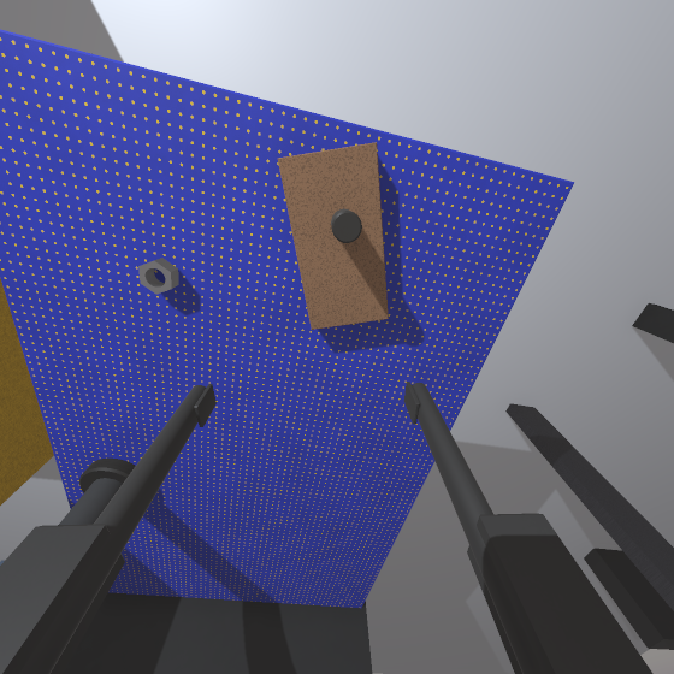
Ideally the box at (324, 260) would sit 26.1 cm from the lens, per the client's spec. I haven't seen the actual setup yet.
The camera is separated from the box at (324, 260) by 29.3 cm.
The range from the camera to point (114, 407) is 39.4 cm.
